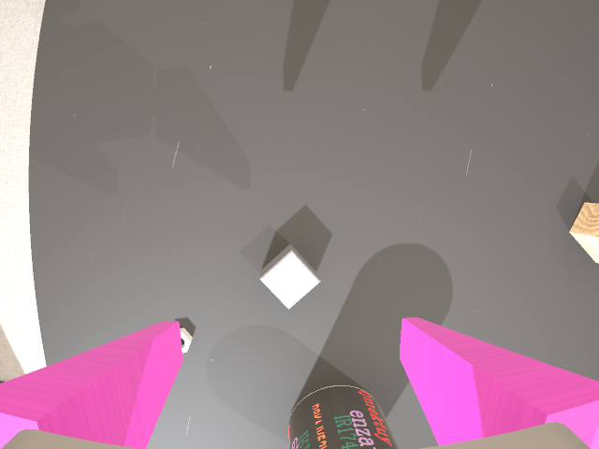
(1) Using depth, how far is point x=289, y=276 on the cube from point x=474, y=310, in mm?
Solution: 151 mm
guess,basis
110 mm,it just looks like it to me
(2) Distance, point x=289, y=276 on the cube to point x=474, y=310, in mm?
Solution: 151 mm
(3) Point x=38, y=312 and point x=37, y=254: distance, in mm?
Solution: 48 mm
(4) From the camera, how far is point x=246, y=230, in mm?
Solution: 263 mm
